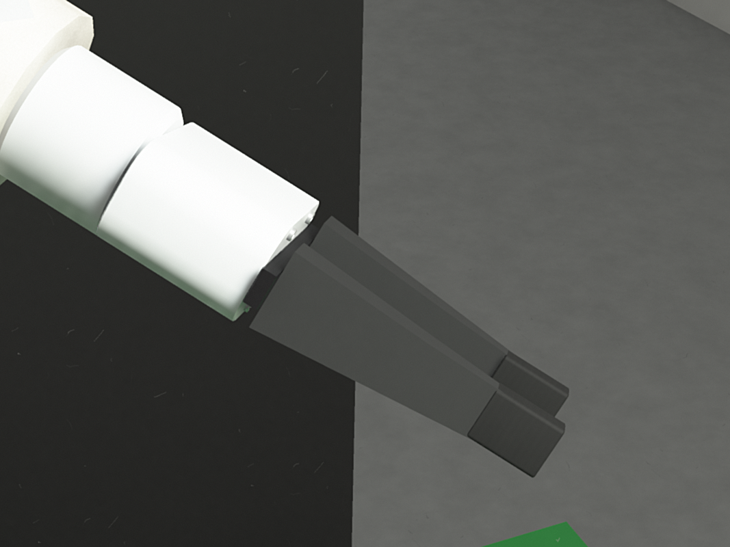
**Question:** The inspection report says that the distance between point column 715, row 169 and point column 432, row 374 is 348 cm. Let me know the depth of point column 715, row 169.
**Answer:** about 411.3 cm

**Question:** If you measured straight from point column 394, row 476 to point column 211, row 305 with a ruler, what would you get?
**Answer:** about 229.9 cm

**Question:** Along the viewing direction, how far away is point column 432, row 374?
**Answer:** about 75.4 cm

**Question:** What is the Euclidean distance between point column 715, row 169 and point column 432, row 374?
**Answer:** 348 cm

